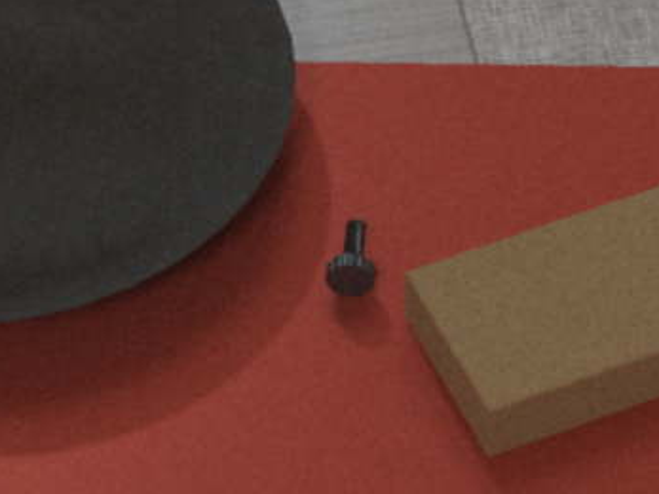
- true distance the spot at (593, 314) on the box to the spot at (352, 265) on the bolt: 2.9 inches
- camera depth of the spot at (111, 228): 46.4 inches
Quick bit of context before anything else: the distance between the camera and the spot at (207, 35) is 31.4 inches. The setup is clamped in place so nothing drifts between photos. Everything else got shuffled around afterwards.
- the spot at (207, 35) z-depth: 31.4 inches
